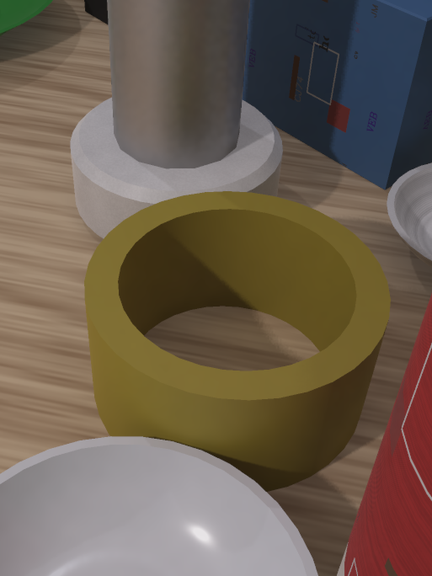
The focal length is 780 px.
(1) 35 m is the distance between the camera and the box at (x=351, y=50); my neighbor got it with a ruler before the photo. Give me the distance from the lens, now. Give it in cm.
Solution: That 35 m doesn't fit this picture. I'd estimate 35 cm.
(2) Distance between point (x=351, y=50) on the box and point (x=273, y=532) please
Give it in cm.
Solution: 22.5 cm.
